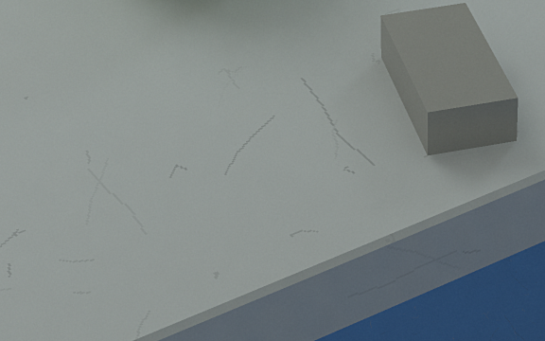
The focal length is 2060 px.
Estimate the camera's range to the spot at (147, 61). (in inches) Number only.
28.6

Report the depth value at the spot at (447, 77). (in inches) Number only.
26.8

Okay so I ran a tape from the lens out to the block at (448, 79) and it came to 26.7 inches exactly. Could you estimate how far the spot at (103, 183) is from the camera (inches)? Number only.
26.4

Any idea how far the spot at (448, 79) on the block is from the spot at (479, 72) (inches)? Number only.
0.4

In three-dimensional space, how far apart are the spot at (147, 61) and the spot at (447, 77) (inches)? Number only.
4.4

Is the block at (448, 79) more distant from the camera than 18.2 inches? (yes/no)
yes

